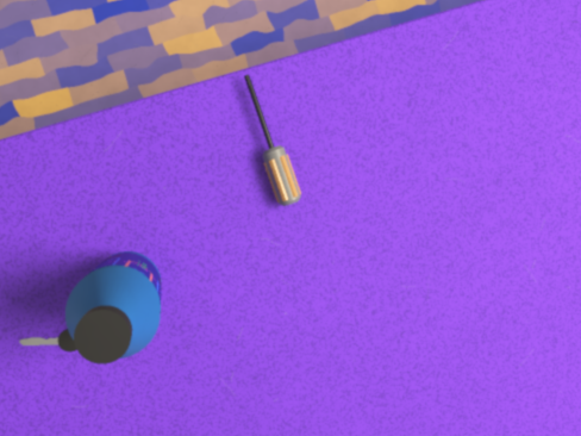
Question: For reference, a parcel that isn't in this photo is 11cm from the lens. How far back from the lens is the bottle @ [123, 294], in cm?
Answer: 28.5cm

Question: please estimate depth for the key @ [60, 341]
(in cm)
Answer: 41.9cm

